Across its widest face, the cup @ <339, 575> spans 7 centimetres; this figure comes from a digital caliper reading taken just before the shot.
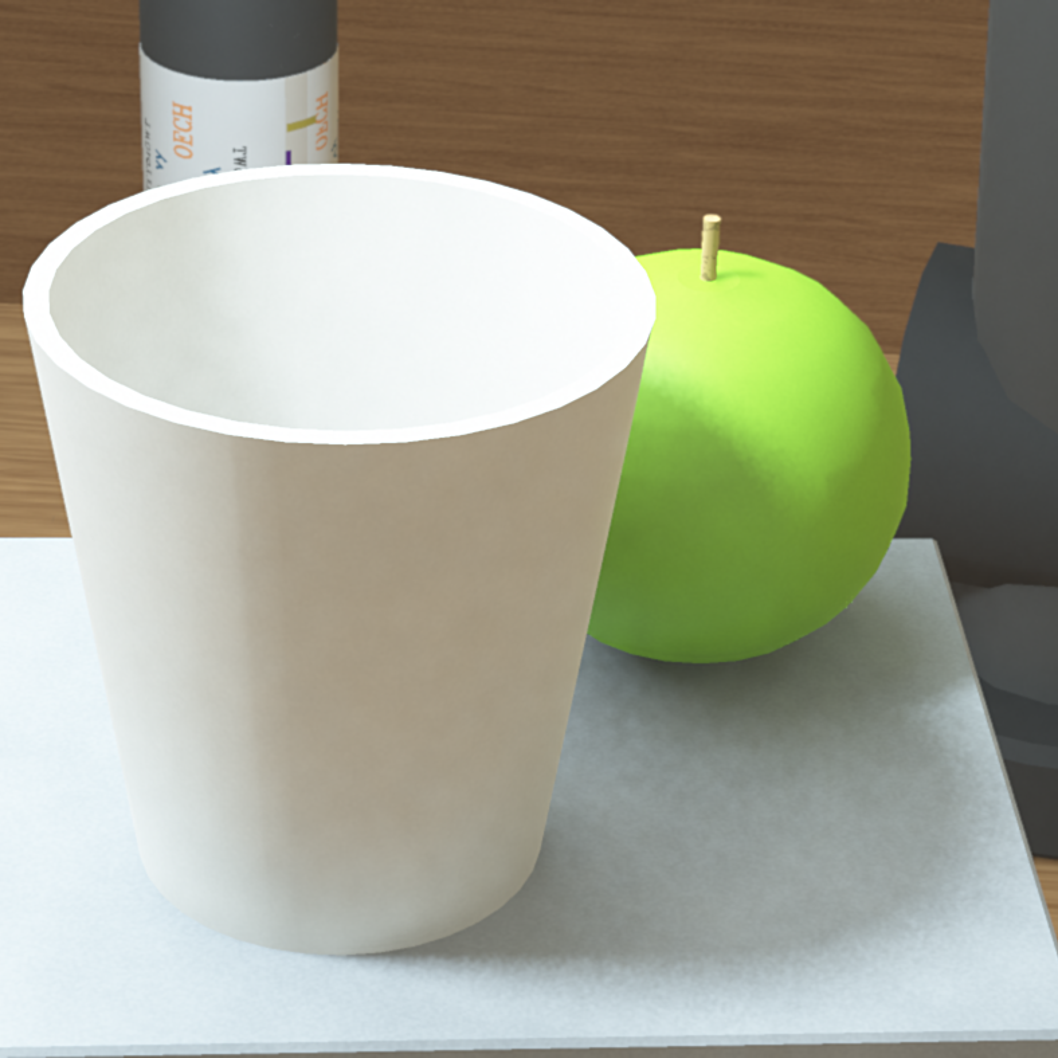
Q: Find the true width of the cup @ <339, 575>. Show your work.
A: True size ≈ 7.0 cm (from the question)
There's nothing to calculate: the width is 7.0 cm.
